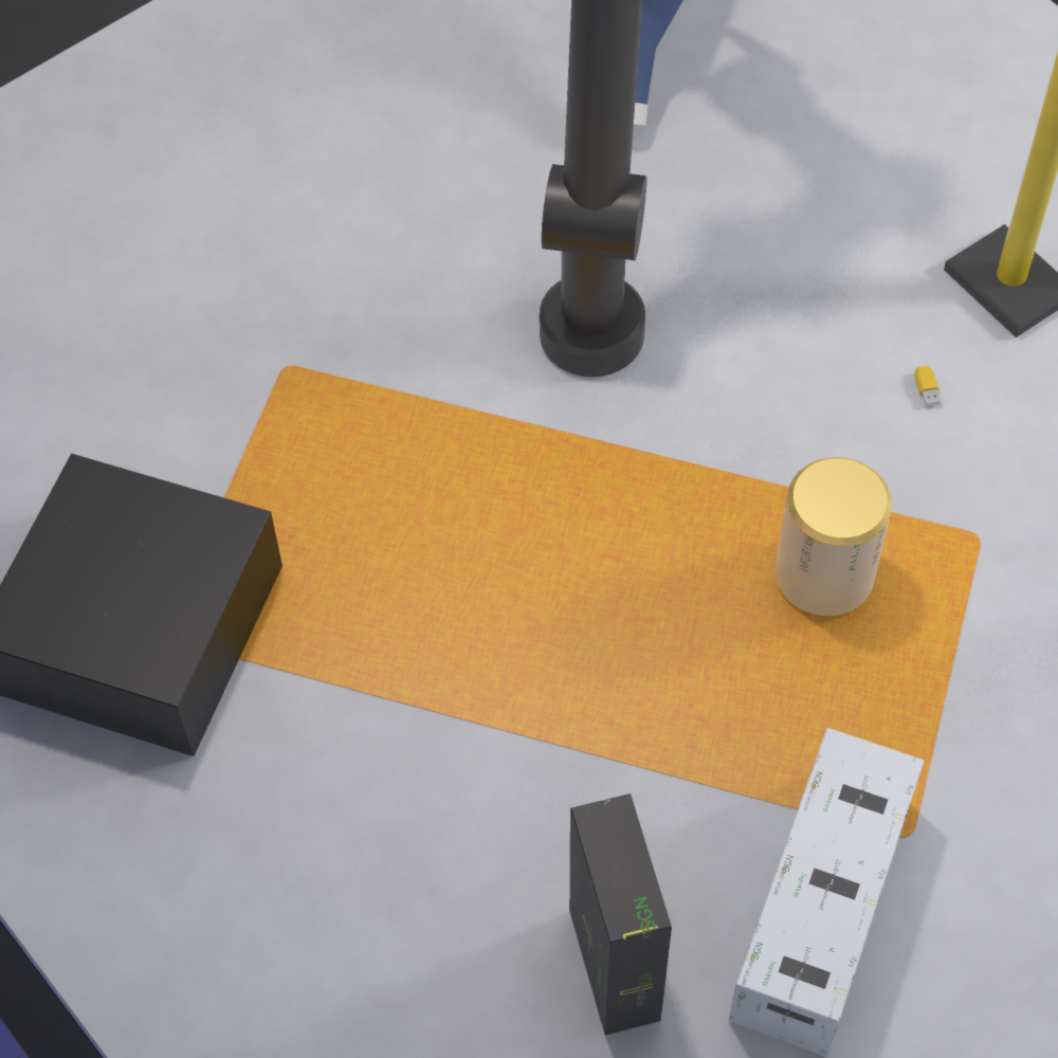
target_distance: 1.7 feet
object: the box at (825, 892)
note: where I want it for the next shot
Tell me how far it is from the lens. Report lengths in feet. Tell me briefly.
I'd estimate 4.7 feet.

